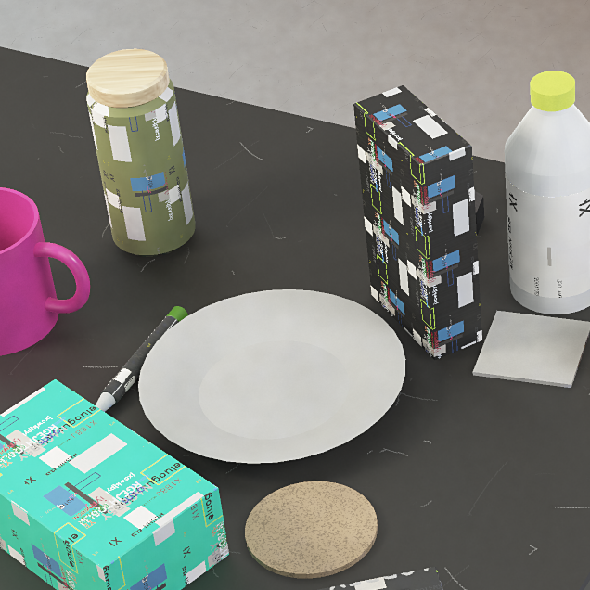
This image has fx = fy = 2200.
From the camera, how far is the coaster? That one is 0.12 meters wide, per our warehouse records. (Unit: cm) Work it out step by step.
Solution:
Actual span ≈ 12.0 cm (your figure)
Edges: (245, 530), (377, 530)
Apparent span = 377 - 245 = 132 px
Depth = focal length * actual span / apparent span = 2200 * 12.0 / 132 = 200.0 cm
